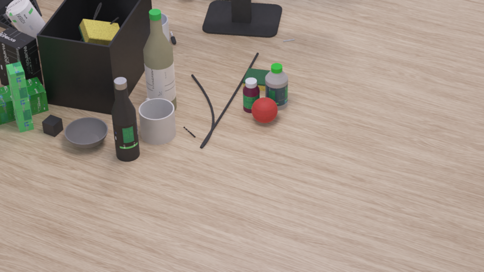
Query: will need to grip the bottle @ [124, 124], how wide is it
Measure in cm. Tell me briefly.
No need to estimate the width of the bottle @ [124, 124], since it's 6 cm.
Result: Based on your figure, 6 cm.
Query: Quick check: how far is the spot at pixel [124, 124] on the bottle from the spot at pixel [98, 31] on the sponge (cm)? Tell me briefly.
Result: 36 cm
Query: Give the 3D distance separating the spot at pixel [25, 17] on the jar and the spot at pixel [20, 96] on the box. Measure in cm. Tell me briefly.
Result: 33 cm
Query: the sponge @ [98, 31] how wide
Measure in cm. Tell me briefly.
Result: 10 cm
